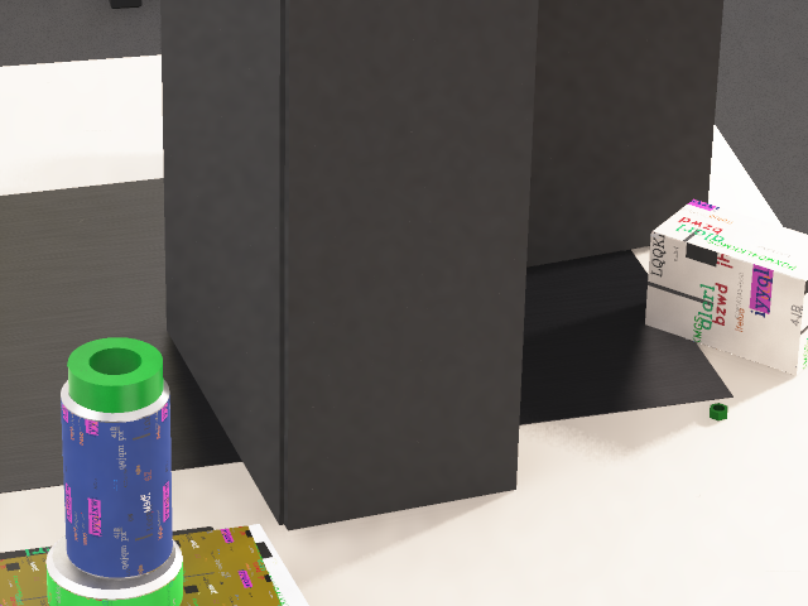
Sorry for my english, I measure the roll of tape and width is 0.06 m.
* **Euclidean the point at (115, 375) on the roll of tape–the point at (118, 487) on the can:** 0.08 m
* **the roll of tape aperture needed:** 0.06 m
